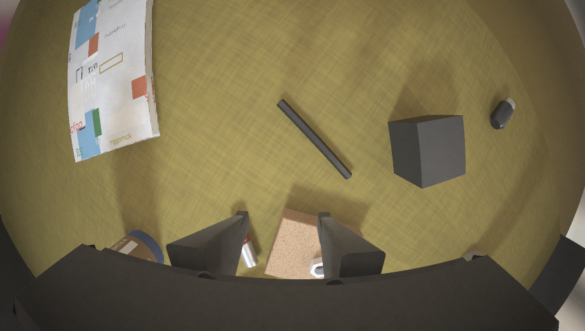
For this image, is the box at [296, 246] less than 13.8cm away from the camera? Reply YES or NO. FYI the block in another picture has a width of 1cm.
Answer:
NO.
